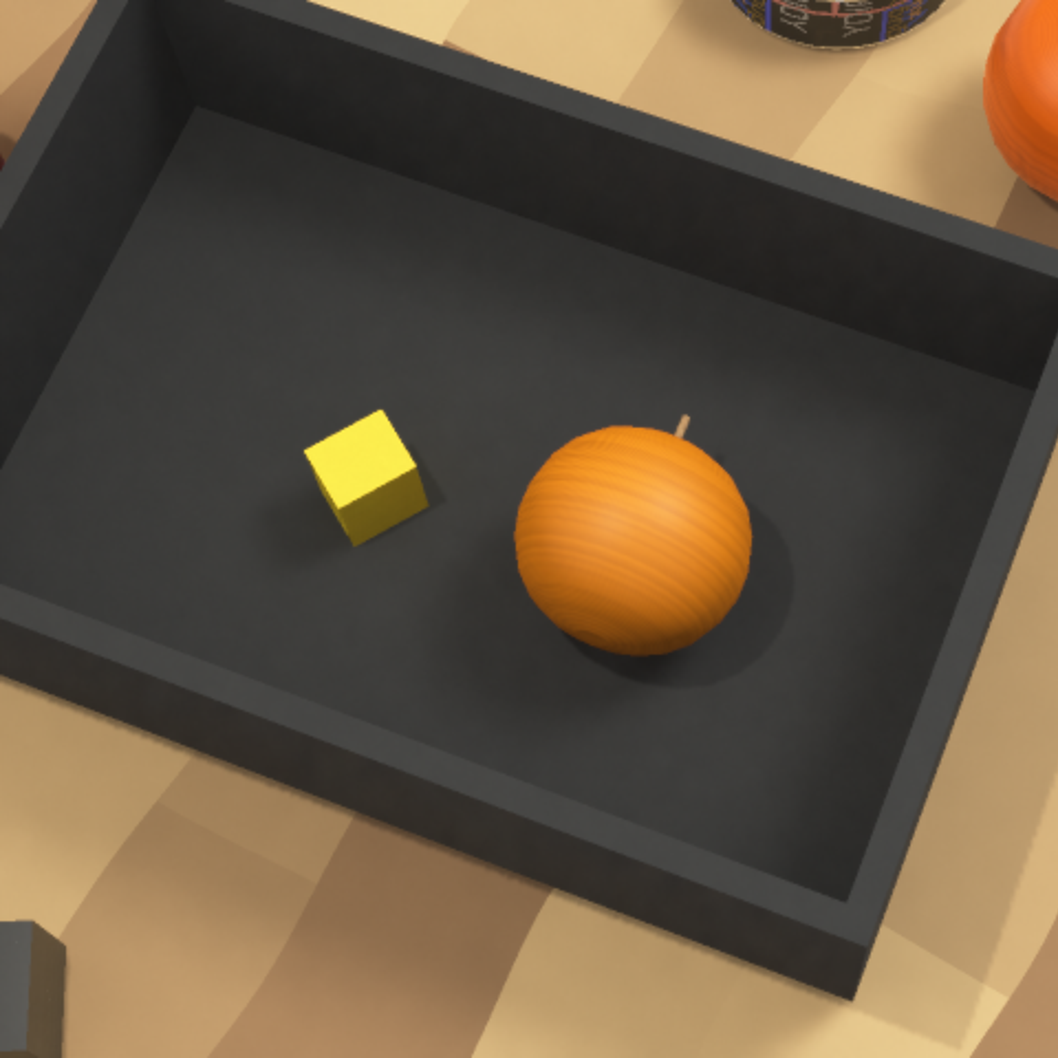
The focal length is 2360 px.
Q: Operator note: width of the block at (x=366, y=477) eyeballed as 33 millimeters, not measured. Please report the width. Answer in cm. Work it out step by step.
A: Depth ≈ 67.1 cm
Endpoints: (326, 500), (408, 455)
Apparent size = √((408 - 326)² + (500 - 455)²) = 94 px
Actual size = depth × apparent size / focal length = 67.1 × 94 / 2360 = 2.7 cm
